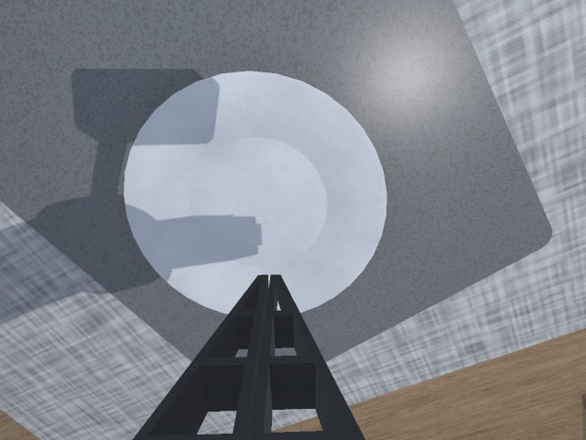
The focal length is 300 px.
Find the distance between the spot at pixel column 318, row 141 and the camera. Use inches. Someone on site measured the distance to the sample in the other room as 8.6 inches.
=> about 7.2 inches
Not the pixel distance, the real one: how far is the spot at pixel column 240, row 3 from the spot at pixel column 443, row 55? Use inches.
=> about 4.7 inches
